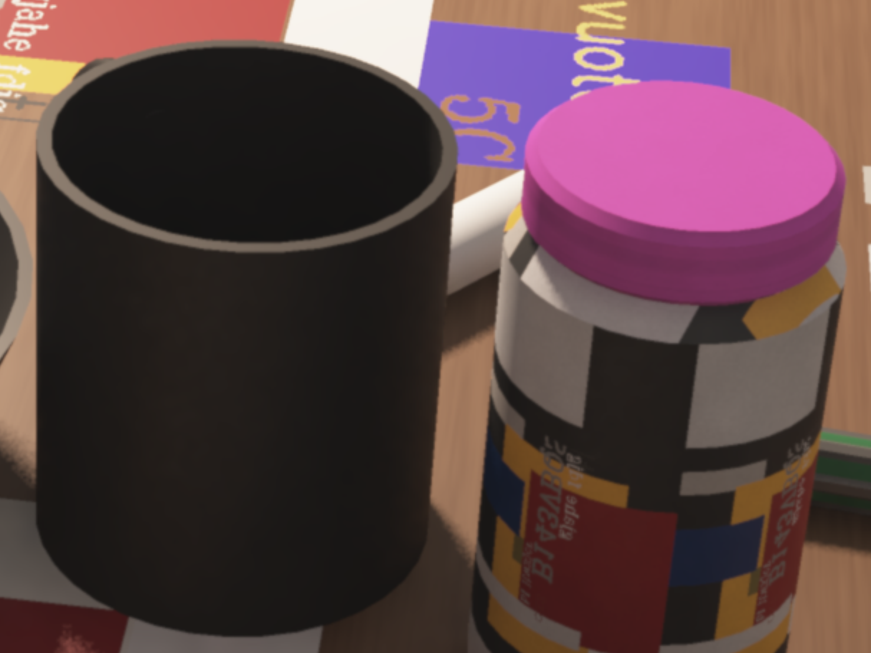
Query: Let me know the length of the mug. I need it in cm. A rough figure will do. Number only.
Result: 12
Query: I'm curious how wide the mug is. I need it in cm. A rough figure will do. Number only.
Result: 8
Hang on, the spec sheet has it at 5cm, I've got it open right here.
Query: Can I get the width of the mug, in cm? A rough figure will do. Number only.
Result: 5
